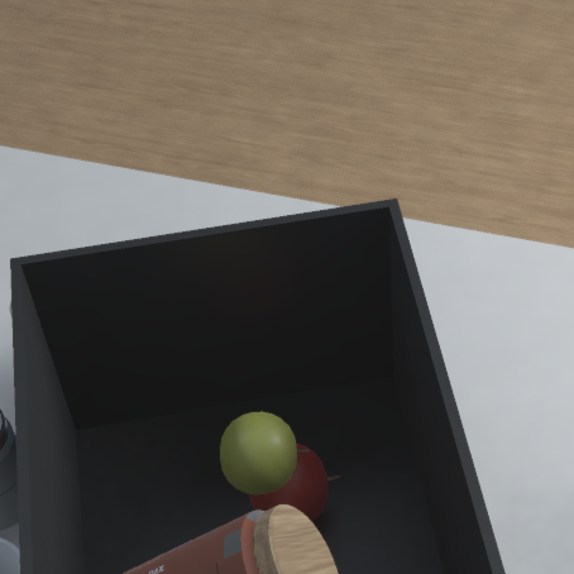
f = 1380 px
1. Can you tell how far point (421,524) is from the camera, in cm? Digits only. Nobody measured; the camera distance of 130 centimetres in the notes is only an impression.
113.6
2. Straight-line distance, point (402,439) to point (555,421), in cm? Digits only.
13.6
